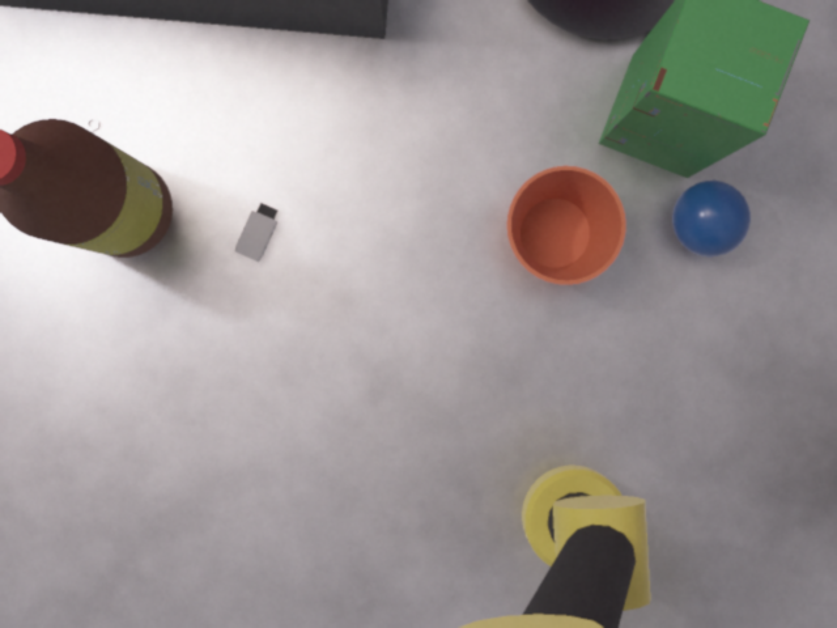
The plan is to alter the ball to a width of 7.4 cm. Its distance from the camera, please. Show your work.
Physical size ~ 5.5 cm
Opposite edges: (672, 218), (750, 218)
Size in pixels = 750 - 672 = 78 px
Focal length ~ 1250 px
Depth = focal length * physical size / size in pixels = 1250 * 5.5 / 78 = 88.1 cm
